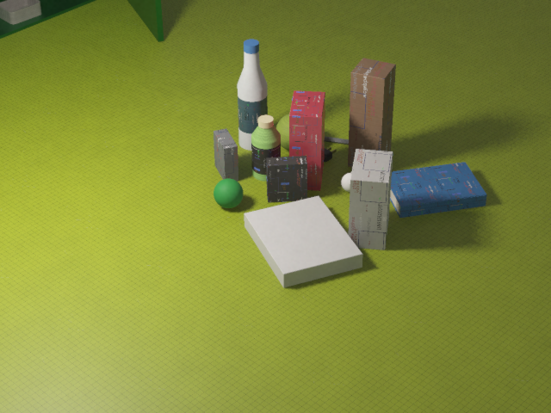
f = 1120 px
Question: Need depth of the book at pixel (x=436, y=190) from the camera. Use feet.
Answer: About 7 feet

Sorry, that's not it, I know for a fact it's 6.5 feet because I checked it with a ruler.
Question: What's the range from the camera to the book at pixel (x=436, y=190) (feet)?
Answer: 6.5 feet

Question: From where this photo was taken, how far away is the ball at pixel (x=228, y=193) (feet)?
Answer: About 6.4 feet

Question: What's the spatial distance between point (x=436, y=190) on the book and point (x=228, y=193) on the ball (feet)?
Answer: About 1.2 feet

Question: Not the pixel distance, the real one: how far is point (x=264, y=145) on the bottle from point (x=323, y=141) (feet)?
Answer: About 0.4 feet

